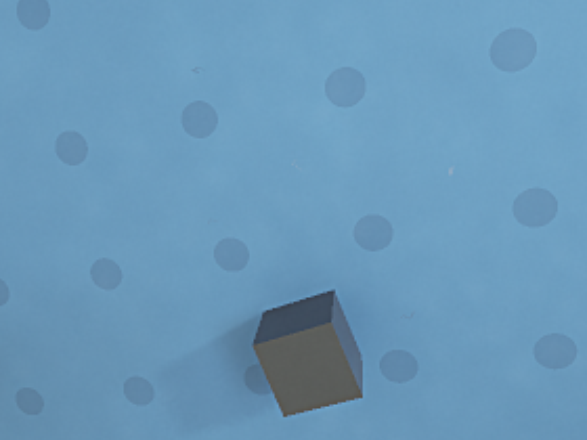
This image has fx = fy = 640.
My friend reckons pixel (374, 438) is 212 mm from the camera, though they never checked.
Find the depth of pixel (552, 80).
241 mm
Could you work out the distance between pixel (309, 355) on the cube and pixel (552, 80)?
131 mm
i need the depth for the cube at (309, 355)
244 mm
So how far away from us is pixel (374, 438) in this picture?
287 mm
